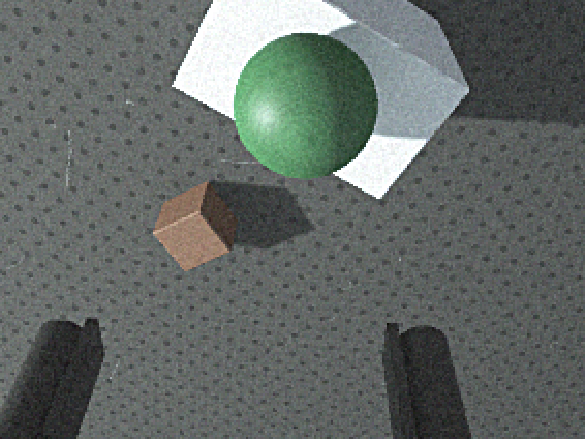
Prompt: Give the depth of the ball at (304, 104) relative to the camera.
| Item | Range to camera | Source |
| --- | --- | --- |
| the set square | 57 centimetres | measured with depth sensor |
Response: Depth: 17.1 centimetres.

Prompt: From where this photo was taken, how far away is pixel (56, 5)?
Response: About 27.1 centimetres.

